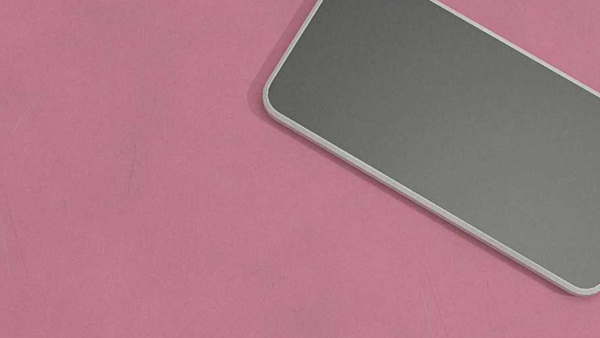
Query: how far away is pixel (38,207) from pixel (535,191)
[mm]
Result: 194
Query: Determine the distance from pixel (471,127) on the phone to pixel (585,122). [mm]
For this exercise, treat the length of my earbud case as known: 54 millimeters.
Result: 45
